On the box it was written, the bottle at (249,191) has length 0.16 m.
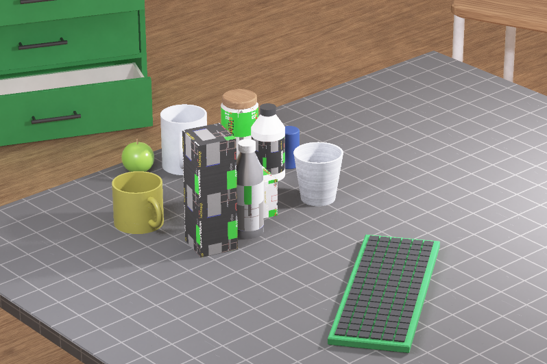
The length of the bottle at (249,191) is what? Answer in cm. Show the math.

Real size ≈ 16.0 cm (given)
So the length is 16.0 cm.
